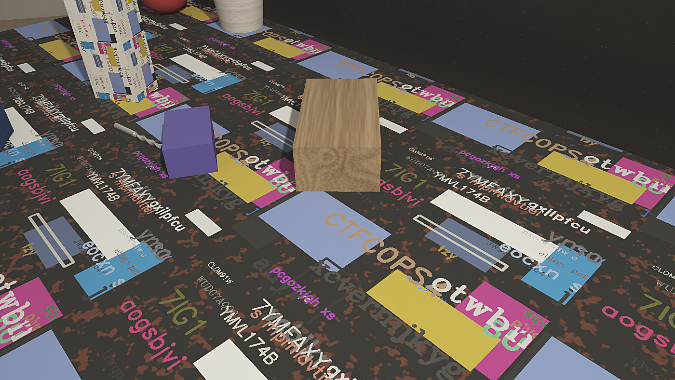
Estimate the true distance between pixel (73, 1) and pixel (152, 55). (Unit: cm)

Roughly 14.7 cm.

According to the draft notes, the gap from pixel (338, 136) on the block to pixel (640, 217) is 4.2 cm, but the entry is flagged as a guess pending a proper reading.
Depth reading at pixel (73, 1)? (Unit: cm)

Roughly 44.1 cm.

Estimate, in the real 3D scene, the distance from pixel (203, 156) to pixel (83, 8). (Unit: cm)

Roughly 18.9 cm.

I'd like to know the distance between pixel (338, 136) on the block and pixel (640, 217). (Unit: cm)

Roughly 20.7 cm.

